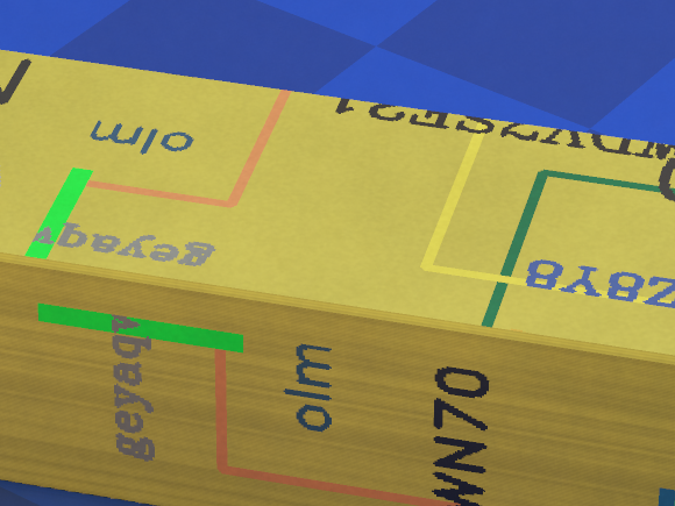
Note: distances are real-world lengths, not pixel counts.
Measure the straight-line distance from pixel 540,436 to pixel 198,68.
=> 0.124 meters
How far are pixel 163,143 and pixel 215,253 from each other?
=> 0.025 meters
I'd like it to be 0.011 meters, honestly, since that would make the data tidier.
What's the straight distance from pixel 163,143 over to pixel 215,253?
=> 0.025 meters
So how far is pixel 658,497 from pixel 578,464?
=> 0.01 meters
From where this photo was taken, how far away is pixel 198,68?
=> 0.563 meters
